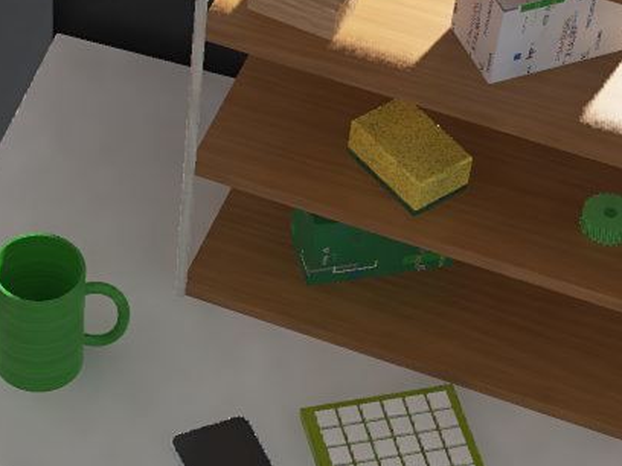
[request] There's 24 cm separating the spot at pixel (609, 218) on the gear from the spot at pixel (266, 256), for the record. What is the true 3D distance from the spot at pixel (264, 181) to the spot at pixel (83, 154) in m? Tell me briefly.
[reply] 0.21m
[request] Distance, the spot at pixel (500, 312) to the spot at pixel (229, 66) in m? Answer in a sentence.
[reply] I get 0.29m.
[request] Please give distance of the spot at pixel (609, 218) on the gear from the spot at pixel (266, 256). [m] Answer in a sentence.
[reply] I get 0.24m.
